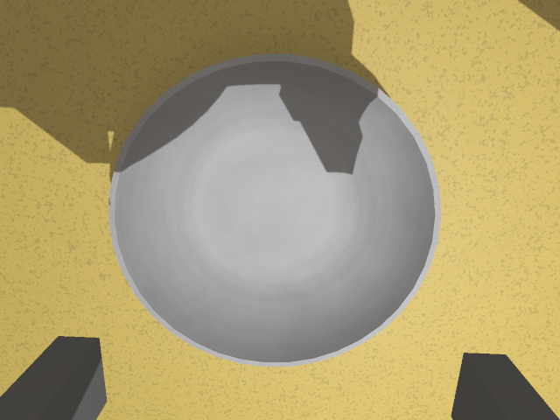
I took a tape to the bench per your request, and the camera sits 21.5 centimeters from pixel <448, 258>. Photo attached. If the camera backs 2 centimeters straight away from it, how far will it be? 23.5 centimeters
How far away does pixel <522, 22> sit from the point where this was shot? 17.8 centimeters
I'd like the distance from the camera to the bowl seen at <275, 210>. 20.2 centimeters
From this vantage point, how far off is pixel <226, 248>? 20.9 centimeters
